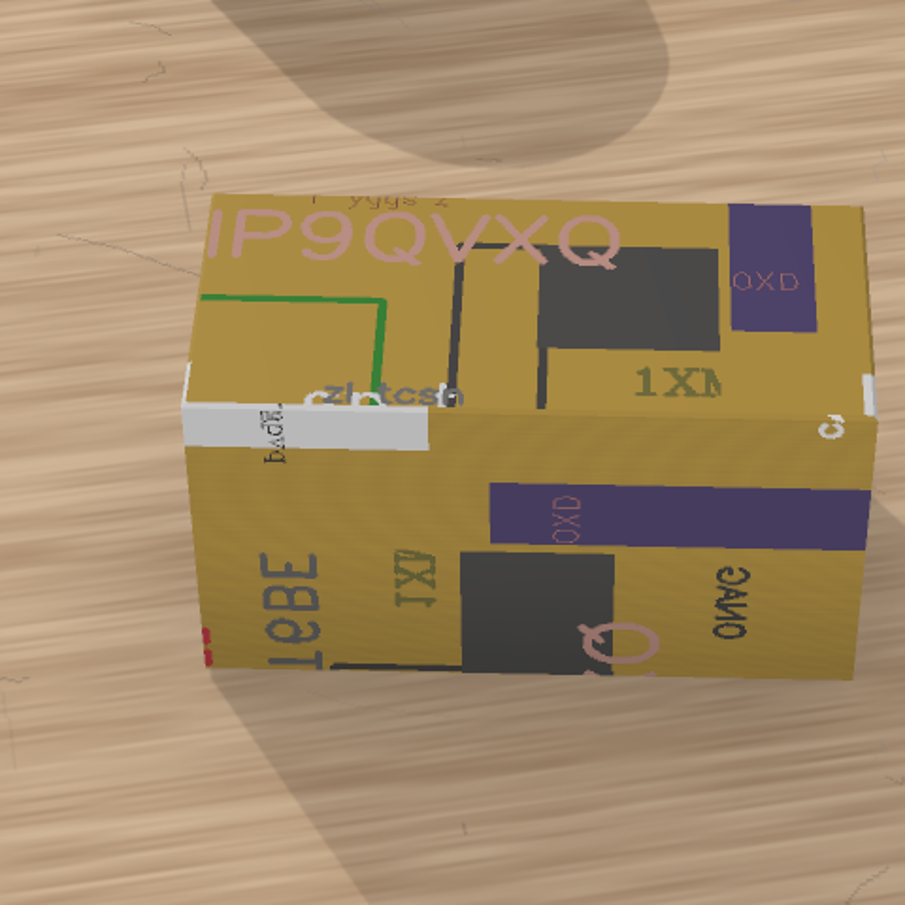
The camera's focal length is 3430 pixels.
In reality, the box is 13 cm wide.
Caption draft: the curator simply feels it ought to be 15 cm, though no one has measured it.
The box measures 13 cm across.
